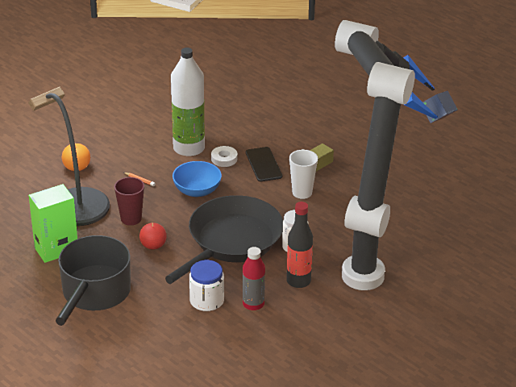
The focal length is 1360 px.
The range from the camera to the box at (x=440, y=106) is 11.6 ft.
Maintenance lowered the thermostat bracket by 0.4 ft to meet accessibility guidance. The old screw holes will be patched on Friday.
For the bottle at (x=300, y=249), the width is 0.2 ft.
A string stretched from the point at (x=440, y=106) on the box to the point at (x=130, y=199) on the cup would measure 2.8 ft.
